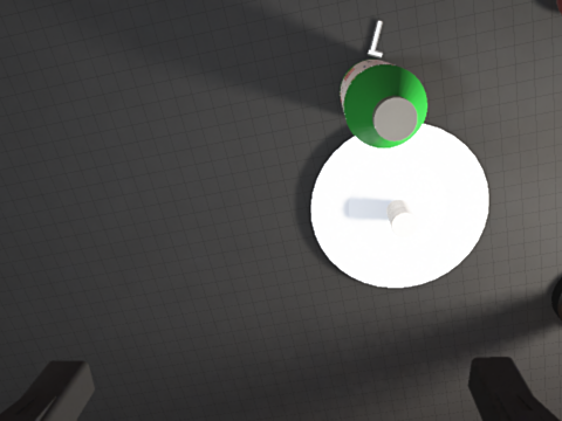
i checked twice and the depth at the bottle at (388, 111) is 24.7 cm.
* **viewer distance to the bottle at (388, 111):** 24.7 cm
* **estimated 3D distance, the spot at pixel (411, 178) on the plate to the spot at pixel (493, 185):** 7.8 cm
